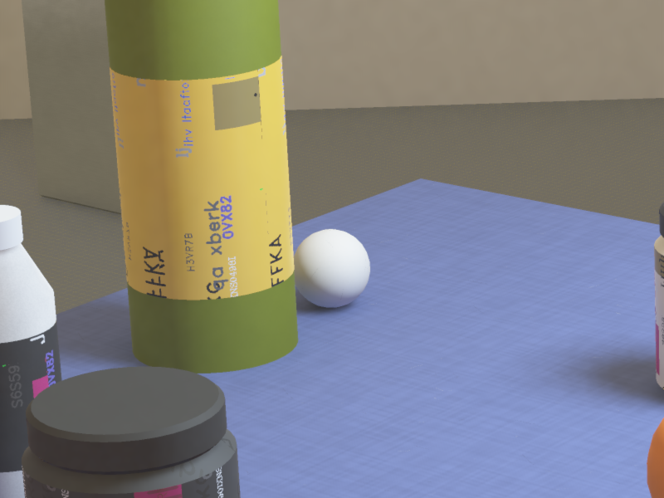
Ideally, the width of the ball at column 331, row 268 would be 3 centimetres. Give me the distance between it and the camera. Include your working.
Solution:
True size ≈ 4.1 cm
Edges: (295, 268), (369, 268)
Size in pixels = 369 - 295 = 74 px
Focal length ≈ 2570 px
Depth = focal length * true size / size in pixels = 2570 * 4.1 / 74 = 142.4 cm
